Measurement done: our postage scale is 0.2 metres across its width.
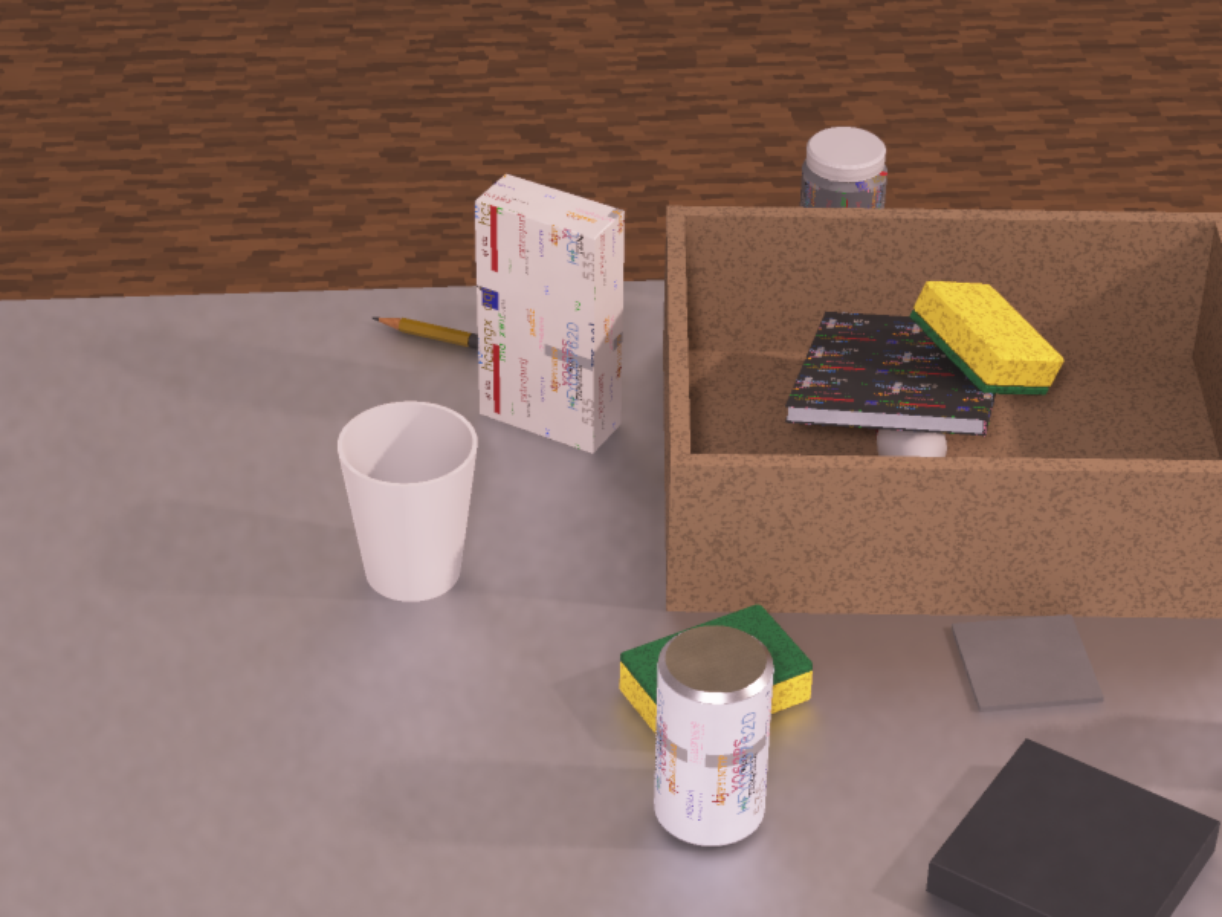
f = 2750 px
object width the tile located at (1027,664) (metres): 0.08
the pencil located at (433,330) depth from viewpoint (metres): 2.02
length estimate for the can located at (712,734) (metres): 0.13
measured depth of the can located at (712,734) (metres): 1.56
